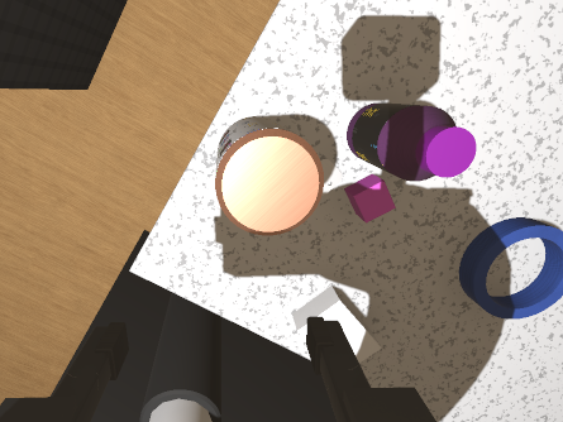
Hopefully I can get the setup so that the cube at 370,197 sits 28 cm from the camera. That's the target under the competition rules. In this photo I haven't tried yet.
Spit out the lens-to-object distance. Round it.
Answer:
34 cm
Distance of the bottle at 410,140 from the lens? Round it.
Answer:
26 cm
